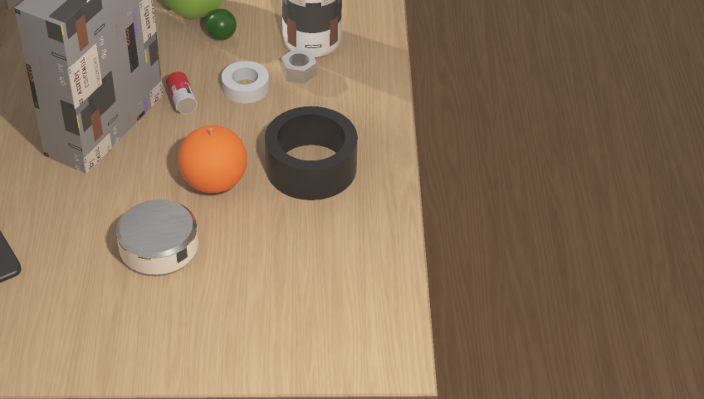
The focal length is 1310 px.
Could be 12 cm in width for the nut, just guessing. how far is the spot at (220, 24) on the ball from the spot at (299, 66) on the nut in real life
They're about 11 cm apart.
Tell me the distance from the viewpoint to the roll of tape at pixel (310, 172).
The camera is 144 cm from the roll of tape at pixel (310, 172).
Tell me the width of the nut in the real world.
The nut: about 4 cm.
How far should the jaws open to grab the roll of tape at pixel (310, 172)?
10 cm
